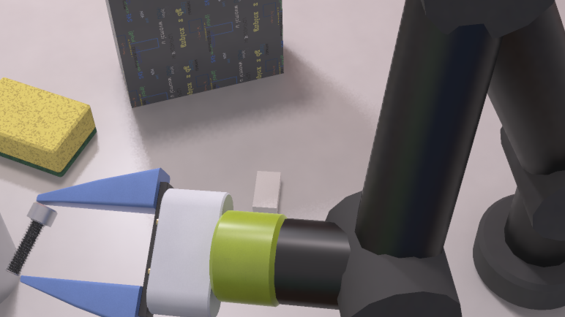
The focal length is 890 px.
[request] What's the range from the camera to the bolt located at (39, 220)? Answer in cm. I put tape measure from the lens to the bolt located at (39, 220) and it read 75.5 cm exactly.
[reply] The stated value is 75.5 cm.
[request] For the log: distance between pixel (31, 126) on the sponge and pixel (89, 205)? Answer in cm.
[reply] I get 24.6 cm.
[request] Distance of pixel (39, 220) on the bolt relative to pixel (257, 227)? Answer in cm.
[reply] 19.8 cm
